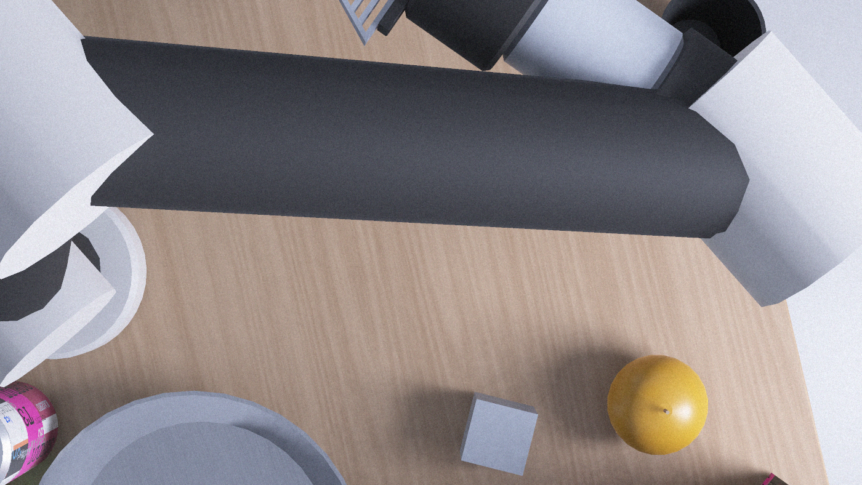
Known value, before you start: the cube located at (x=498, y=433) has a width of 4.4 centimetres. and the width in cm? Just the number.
4.4
